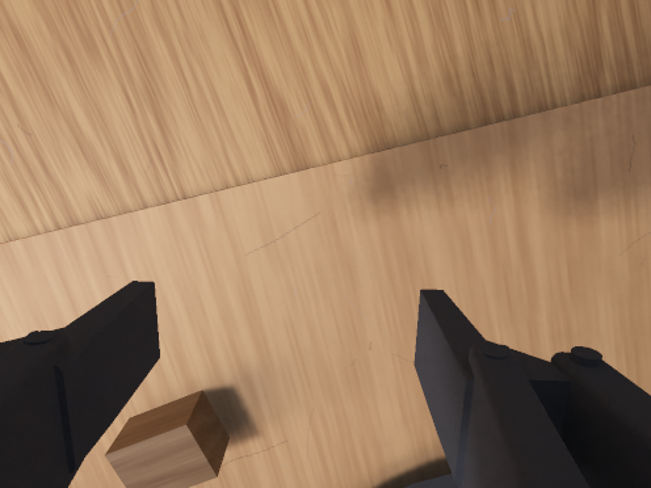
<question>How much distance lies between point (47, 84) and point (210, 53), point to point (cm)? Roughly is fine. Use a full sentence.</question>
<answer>The Euclidean distance from point (47, 84) to point (210, 53) measures 7 centimeters.</answer>
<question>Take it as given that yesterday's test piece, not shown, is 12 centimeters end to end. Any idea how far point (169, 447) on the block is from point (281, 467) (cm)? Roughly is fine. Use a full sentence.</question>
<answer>The vector from point (169, 447) on the block to point (281, 467) has a length of 6 centimeters.</answer>
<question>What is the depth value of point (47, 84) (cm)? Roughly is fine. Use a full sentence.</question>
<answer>The scene depth at point (47, 84) is 19 centimeters.</answer>
